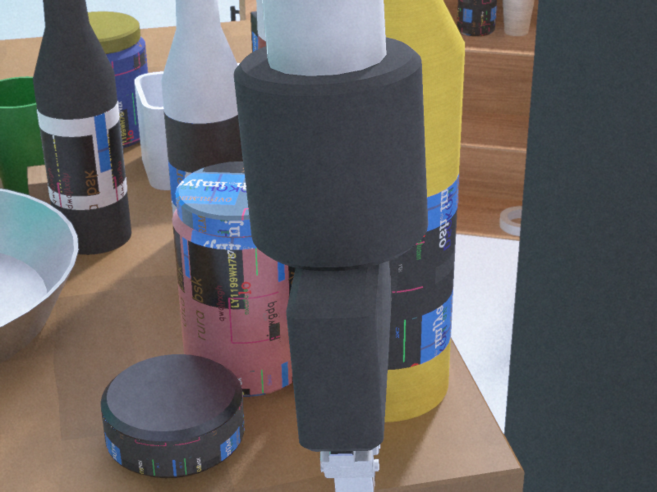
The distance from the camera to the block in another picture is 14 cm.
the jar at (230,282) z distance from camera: 71 cm
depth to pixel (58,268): 86 cm
